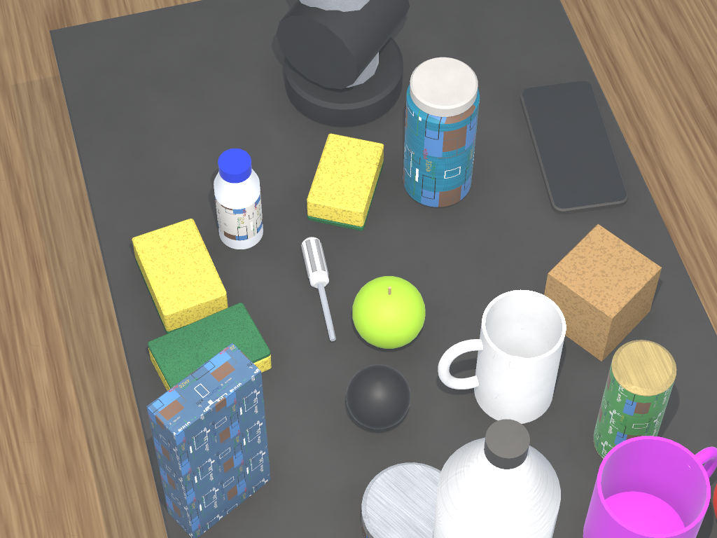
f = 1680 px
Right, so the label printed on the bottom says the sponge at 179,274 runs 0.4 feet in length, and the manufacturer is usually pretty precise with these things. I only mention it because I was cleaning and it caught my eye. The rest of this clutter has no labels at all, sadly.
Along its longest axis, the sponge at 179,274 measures 0.4 feet.
